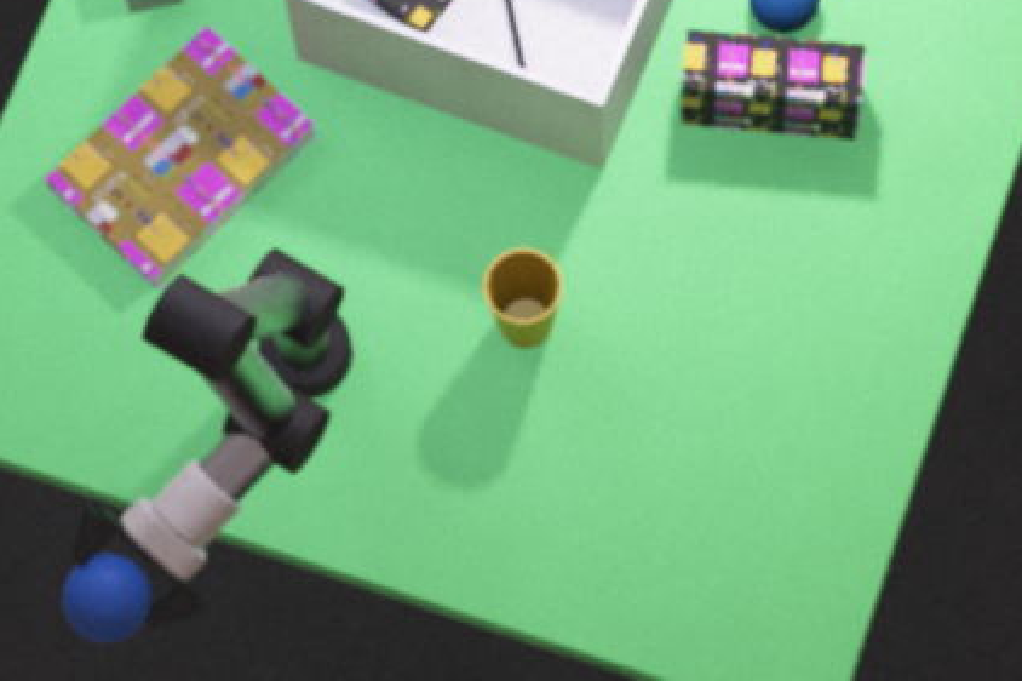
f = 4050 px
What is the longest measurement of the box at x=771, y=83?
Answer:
0.5 ft
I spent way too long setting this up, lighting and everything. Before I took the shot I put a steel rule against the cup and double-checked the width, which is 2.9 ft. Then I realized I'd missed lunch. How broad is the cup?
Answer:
Roughly 0.2 ft. The 2.9 ft figure must have the wrong number or unit.
